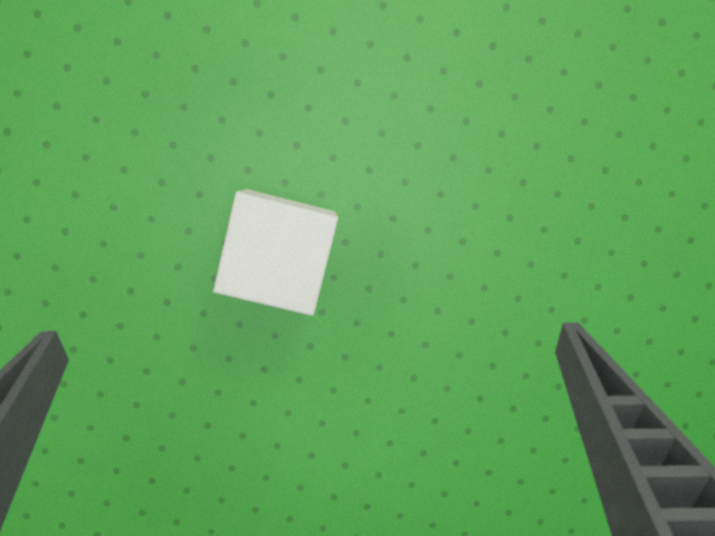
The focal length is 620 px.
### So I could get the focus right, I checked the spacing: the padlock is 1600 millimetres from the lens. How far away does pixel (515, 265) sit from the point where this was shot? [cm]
around 32.3 cm

